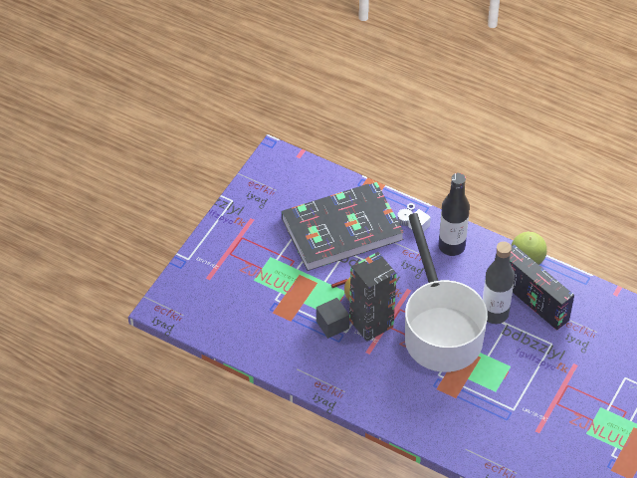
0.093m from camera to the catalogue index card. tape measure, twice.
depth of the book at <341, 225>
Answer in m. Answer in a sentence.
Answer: The camera is 3.97m from the book at <341, 225>.
